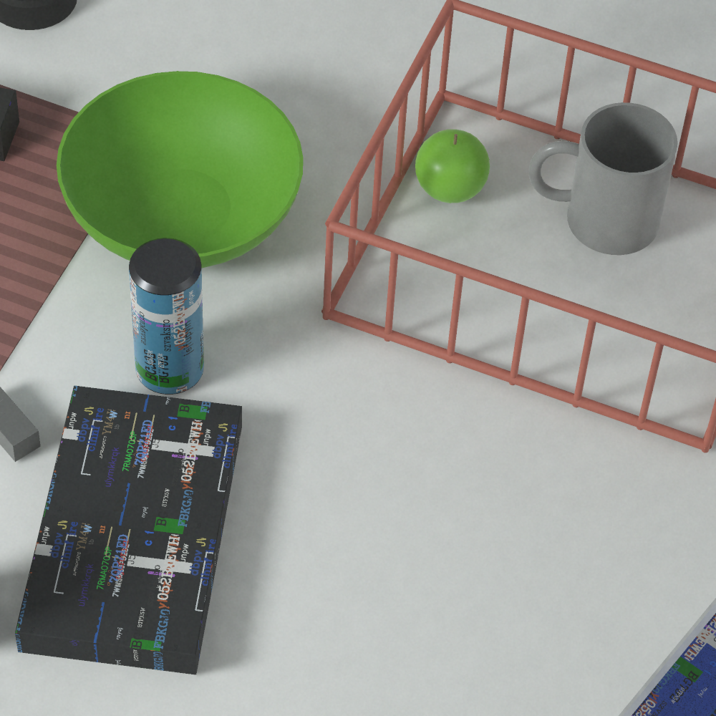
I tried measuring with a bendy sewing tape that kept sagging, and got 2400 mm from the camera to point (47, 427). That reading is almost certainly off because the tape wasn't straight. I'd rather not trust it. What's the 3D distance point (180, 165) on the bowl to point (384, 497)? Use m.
0.36 m
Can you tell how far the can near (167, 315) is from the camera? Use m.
Depth: 1.74 m.
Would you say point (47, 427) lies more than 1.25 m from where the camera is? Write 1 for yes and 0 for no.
1
